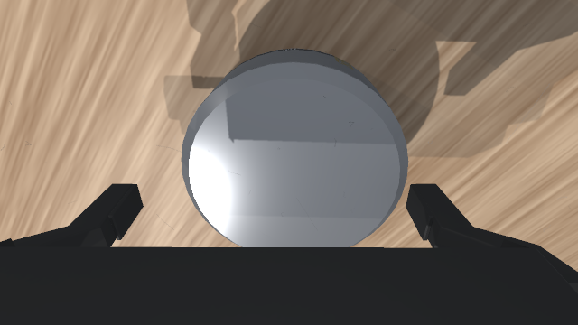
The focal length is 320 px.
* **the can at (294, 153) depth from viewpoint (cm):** 11.1
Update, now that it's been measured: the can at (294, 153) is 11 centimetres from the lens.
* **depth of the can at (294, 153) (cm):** 11
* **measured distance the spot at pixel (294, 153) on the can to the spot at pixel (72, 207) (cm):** 13.4
